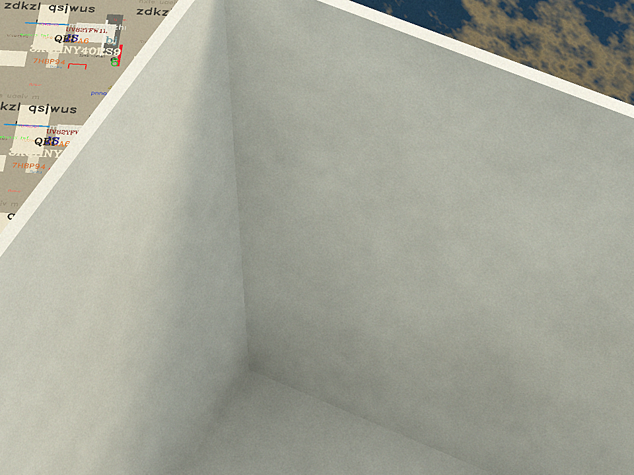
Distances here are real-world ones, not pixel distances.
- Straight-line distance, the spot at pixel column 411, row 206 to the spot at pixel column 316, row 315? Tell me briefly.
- It comes to 90 mm.
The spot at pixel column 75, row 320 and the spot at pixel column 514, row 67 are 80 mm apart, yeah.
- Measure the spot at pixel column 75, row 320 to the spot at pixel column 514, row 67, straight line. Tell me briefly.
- 80 mm, as you mentioned.
